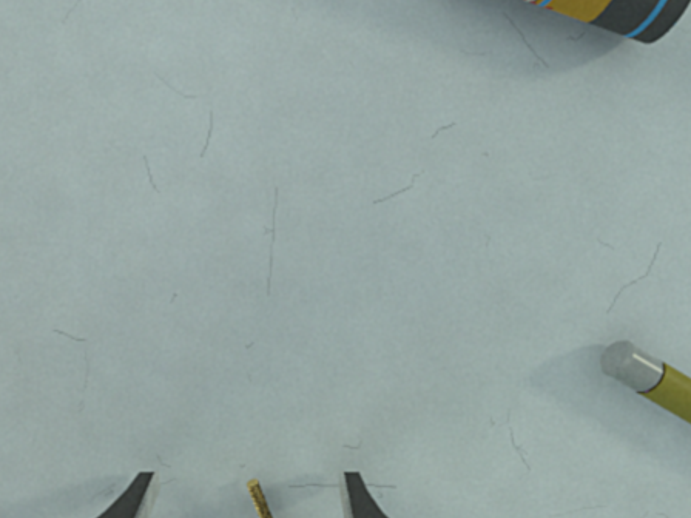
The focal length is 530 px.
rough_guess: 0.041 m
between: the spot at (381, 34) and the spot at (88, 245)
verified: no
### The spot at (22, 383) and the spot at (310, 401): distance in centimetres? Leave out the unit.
8.8

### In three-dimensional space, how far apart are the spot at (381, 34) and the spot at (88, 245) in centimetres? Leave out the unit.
10.2

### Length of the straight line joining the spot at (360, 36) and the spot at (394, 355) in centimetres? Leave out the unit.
9.1

